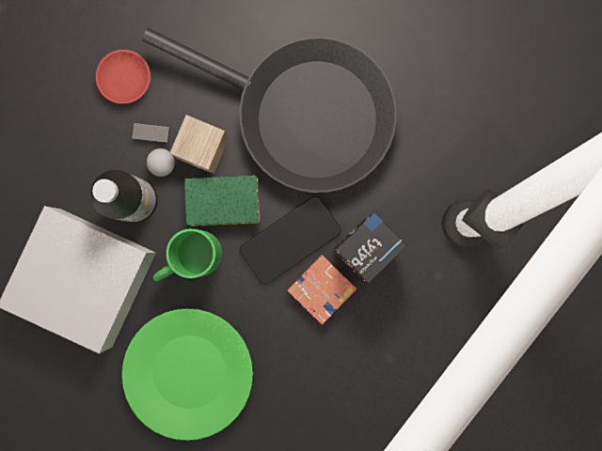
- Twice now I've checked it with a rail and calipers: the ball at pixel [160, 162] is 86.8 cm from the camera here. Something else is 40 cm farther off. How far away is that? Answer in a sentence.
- It works out to 126.8 cm.
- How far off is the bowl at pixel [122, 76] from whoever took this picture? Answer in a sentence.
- The depth is 90.4 cm.
